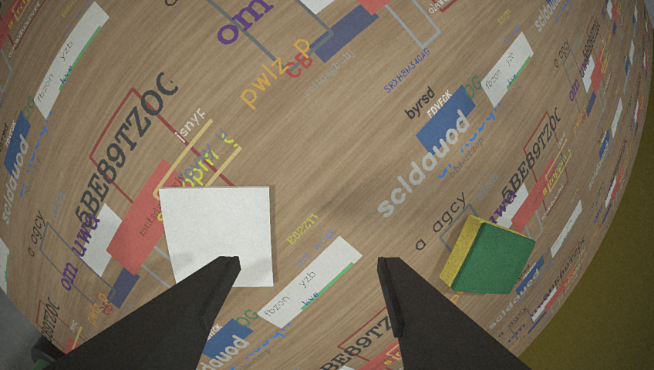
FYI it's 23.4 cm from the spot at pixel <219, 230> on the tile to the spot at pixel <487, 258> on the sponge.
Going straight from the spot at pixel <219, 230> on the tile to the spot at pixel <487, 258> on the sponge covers 23.4 cm.
